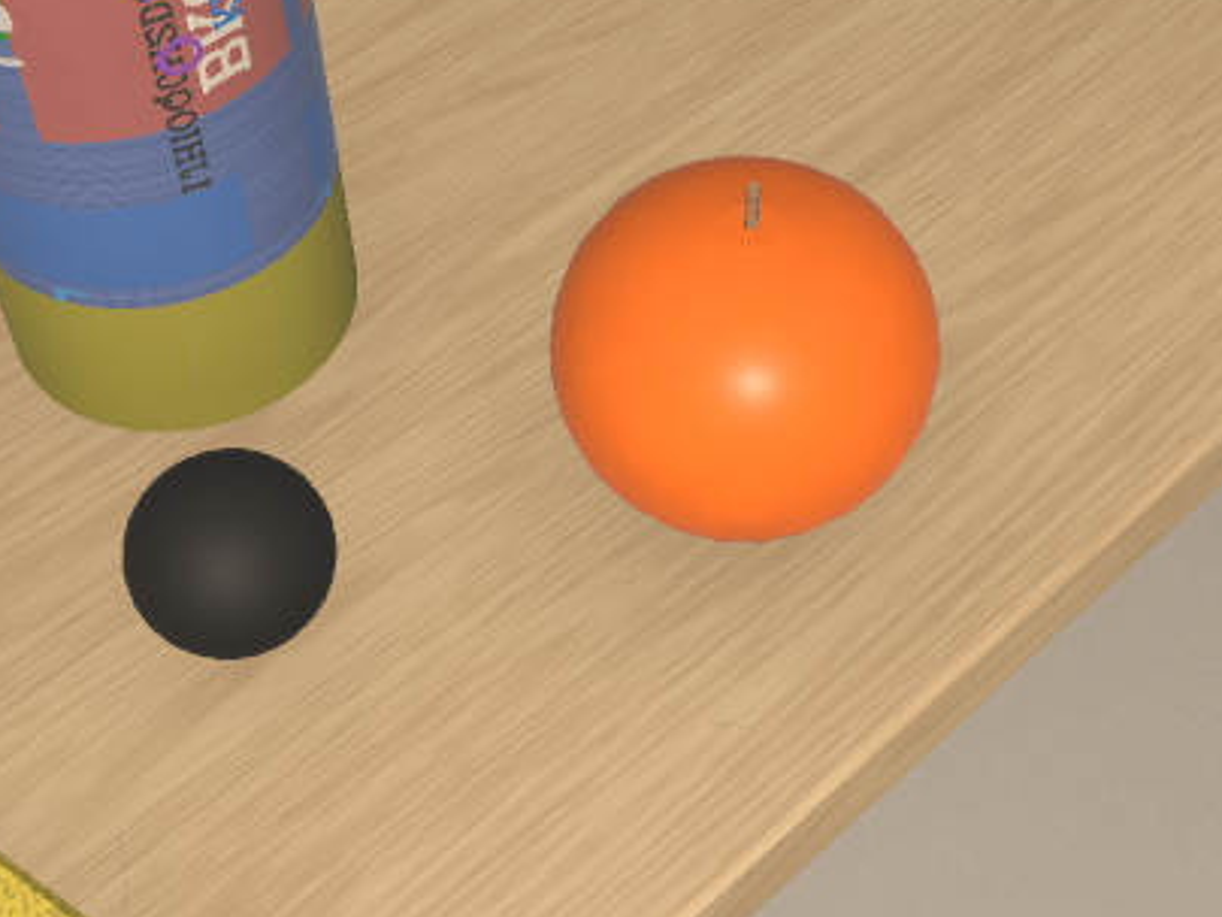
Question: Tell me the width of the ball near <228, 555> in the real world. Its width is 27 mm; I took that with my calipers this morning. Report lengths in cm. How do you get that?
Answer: Real span = 2.7 cm (your figure)
Answer: 2.7 cm
